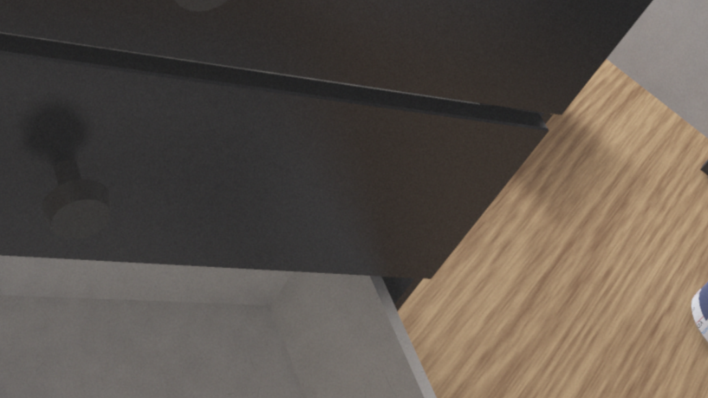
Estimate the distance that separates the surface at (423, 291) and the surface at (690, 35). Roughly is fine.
29 in
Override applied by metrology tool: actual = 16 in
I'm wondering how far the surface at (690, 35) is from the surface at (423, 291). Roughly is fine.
16 in
